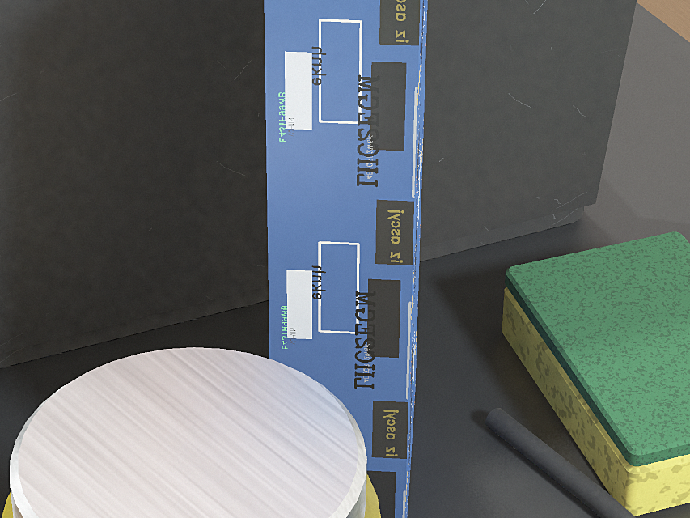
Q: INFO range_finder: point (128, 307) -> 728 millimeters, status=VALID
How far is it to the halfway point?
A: 364 millimeters
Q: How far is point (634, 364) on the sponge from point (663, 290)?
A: 38 millimeters
